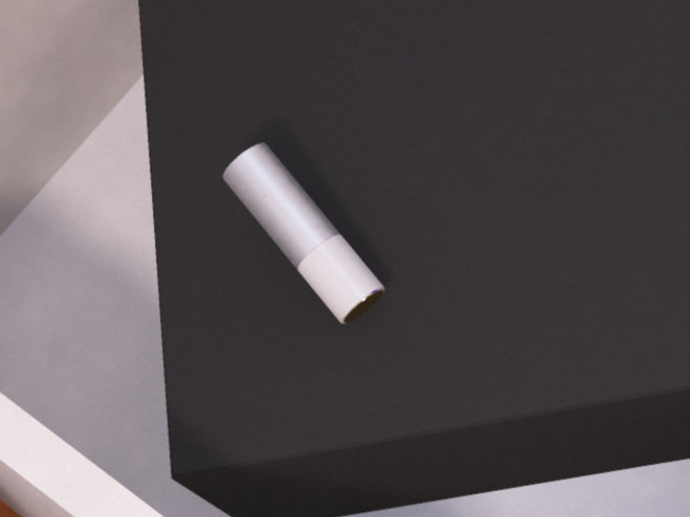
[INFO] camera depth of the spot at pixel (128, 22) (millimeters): 628
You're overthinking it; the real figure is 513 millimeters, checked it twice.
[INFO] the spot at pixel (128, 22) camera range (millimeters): 513
